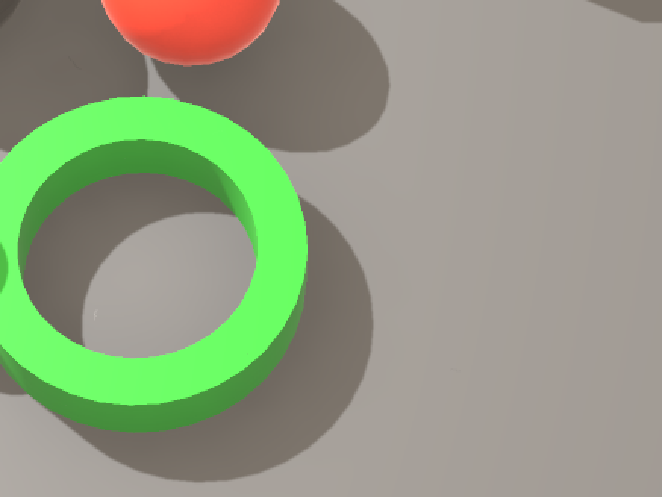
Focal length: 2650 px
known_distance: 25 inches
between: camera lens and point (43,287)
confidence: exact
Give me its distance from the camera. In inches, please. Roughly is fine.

That's 25 inches.

